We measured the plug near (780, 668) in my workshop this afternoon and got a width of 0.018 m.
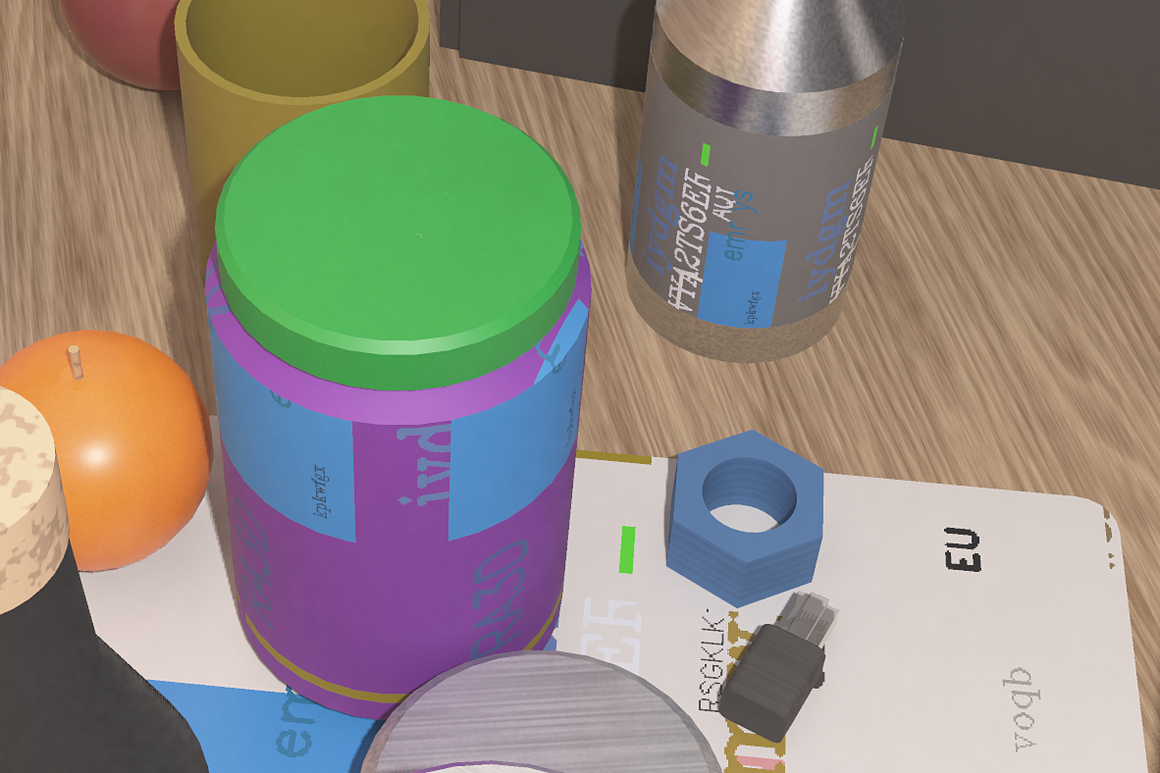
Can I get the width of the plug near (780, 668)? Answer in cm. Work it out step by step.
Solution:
Actual size ≈ 1.8 cm, as given
No estimate is needed, so the answer is 1.8 cm.
